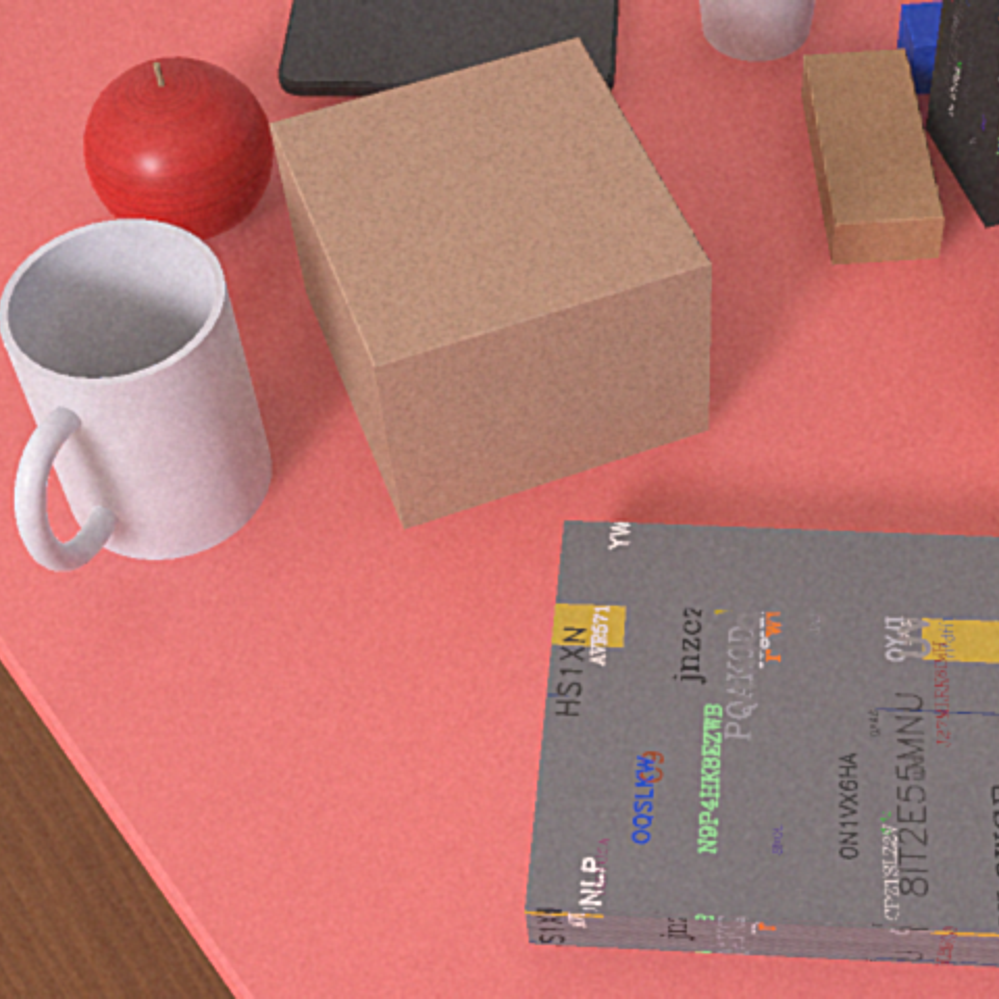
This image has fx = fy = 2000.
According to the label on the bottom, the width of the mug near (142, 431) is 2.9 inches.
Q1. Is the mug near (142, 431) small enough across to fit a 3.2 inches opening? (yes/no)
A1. Yes.

